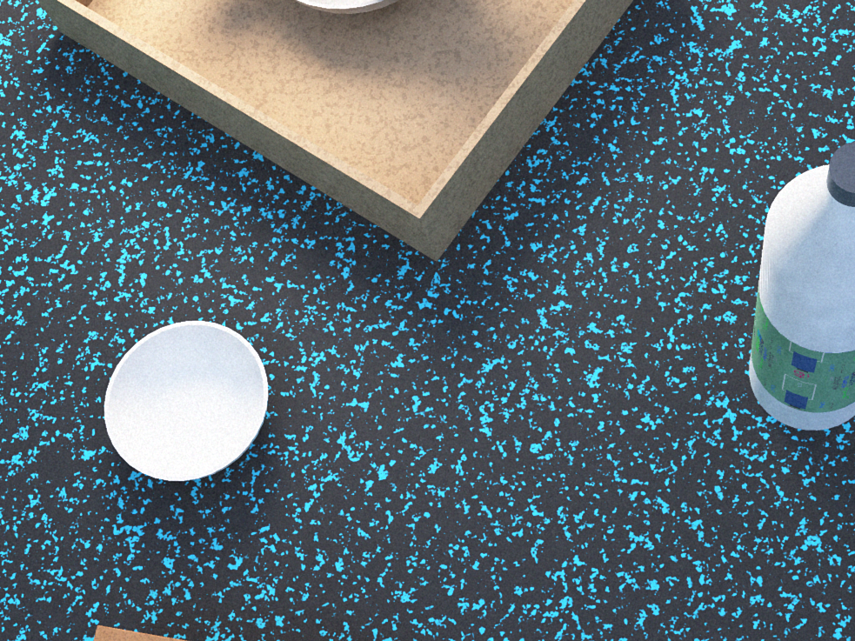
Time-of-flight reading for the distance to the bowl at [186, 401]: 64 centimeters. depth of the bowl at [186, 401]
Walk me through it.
Distance = 64.0 cm, as given
Answer: 64.0 cm
